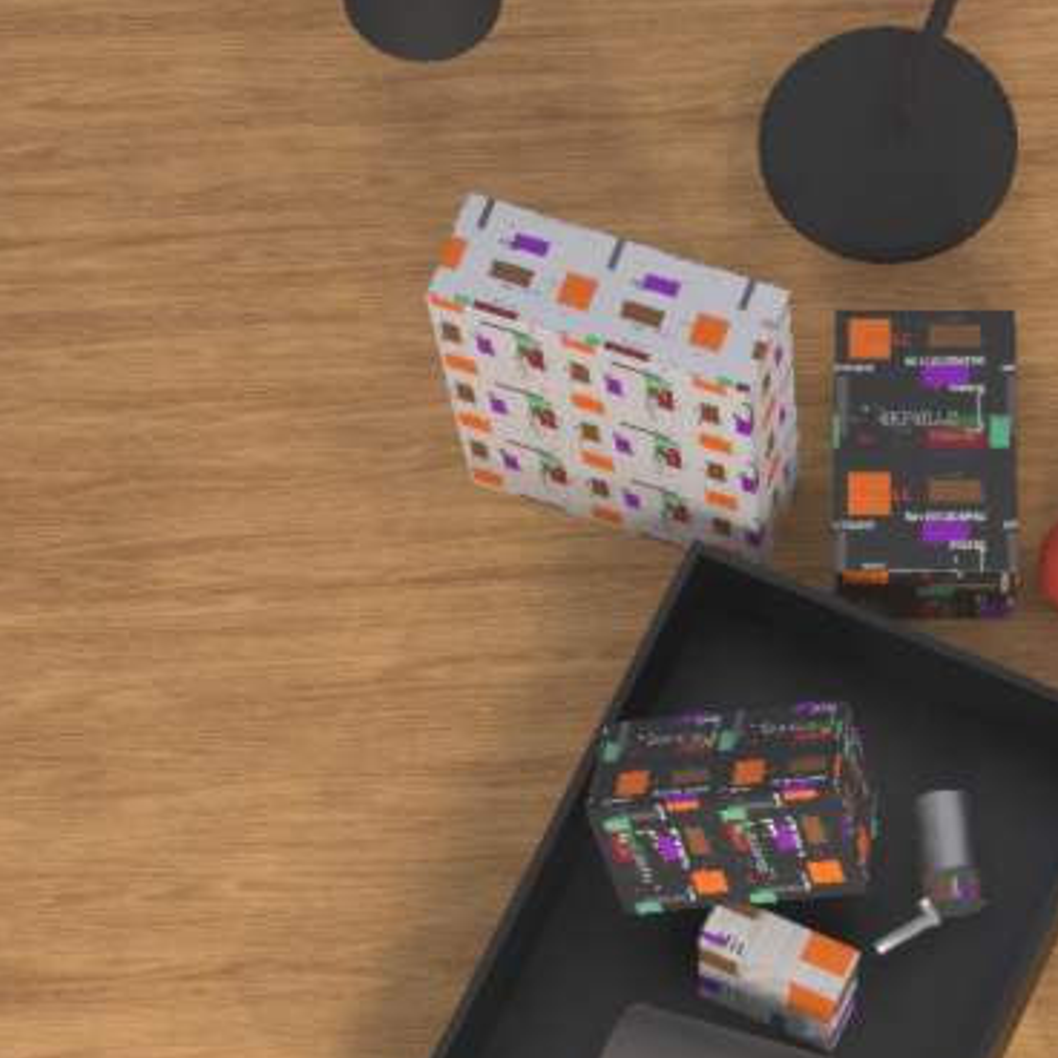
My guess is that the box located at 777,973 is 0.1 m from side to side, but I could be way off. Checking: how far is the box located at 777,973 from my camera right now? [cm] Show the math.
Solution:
Real span ≈ 8.6 cm
Endpoints: (698, 938), (851, 1004)
Span in the image = √((851 − 698)² + (1004 − 938)²) = 167 px
Focal length ≈ 4030 px
Depth = focal length × real span / span in the image = 4030 × 8.6 / 167 = 207.5 cm
